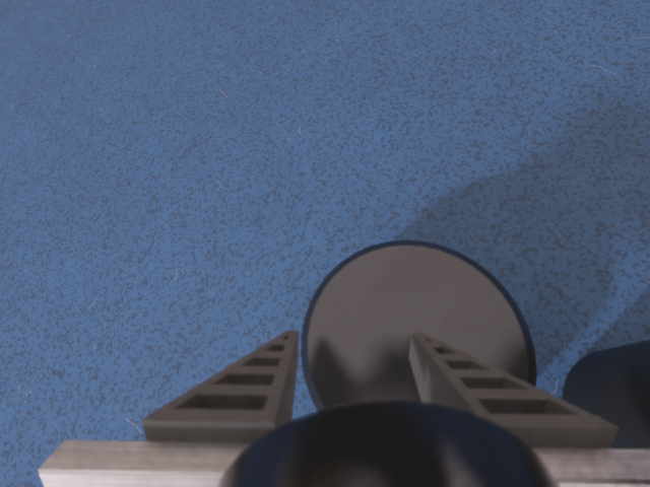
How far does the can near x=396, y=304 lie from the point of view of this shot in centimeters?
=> 11.1
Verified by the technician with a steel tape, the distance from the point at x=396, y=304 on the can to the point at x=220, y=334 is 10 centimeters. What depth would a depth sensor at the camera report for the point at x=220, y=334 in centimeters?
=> 15.6
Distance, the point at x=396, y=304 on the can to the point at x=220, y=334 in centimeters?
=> 10
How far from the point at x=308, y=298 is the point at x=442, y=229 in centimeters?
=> 8
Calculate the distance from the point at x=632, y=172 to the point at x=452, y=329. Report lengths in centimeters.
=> 13
